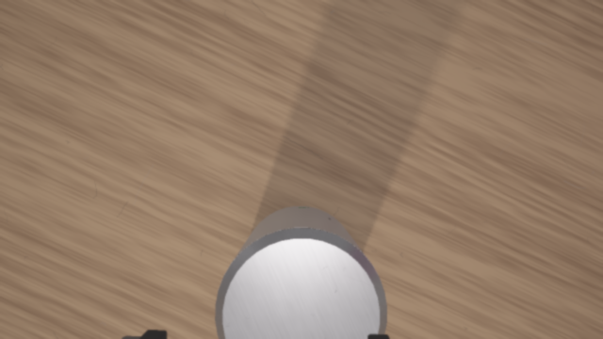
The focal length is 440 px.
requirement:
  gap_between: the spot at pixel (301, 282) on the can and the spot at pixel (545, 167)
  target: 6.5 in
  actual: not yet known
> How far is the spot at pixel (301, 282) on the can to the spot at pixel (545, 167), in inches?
8.1
